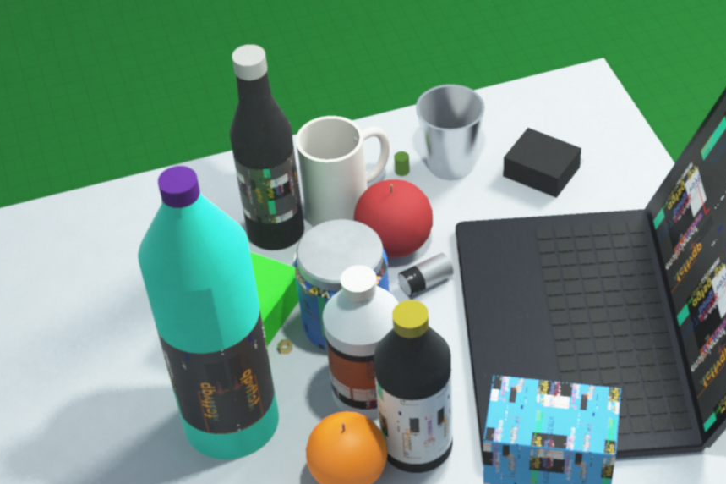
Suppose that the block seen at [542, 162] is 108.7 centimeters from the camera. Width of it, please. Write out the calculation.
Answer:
Distance from the camera: about 108.7 cm (given)
Endpoints: (509, 149), (574, 175)
Apparent span = sqrt((574 - 509)^2 + (175 - 149)^2) = 70 px
Focal length: about 1390 px
Real span = distance from the camera * apparent span / focal length = 108.7 * 70 / 1390 = 5.5 cm
